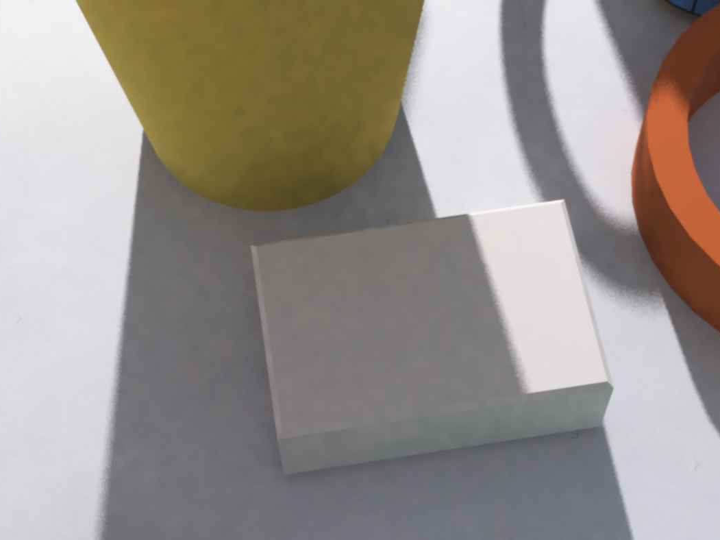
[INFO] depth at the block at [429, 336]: 29.7 cm.
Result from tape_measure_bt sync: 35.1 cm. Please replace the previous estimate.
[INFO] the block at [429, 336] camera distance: 35.1 cm.
